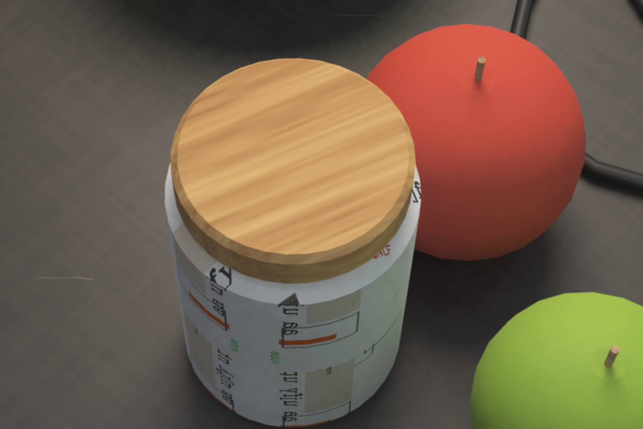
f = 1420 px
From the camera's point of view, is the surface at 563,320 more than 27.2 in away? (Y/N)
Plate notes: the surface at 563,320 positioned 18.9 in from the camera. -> N
